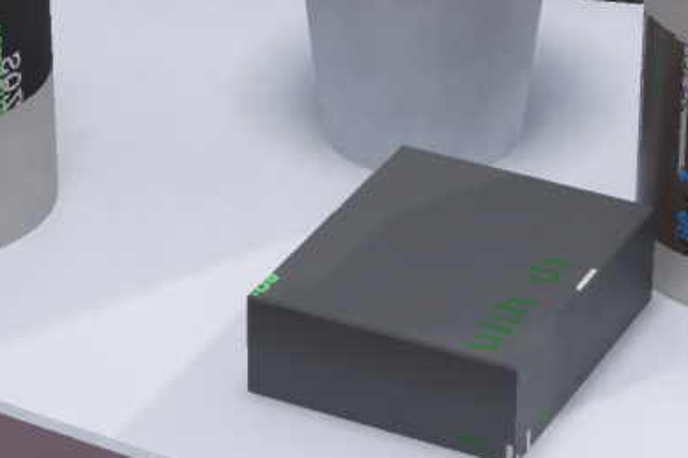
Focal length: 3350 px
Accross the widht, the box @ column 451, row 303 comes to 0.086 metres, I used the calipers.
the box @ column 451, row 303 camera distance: 0.82 metres
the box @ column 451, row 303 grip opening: 0.086 metres
